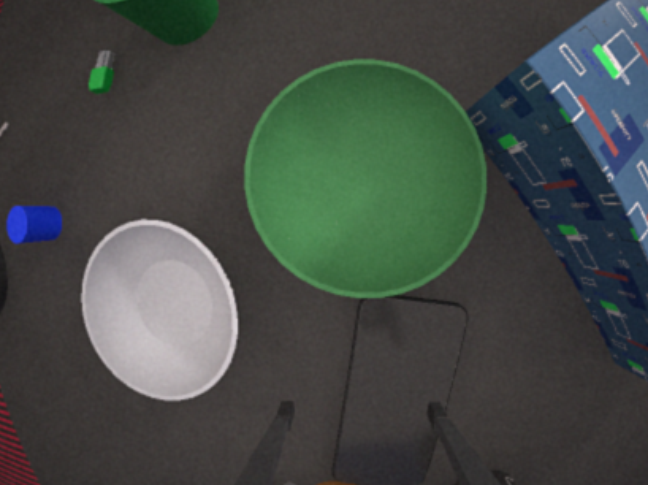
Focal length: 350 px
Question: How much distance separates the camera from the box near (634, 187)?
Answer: Close to 11.8 cm.

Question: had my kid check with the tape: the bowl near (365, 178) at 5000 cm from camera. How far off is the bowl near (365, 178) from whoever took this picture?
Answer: Roughly 21.5 cm. The 5000 cm figure must have the wrong number or unit.

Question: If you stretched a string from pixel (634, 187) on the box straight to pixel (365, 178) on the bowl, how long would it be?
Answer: I get 15.4 cm.

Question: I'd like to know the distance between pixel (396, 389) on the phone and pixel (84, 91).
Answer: My estimate is 33 cm.

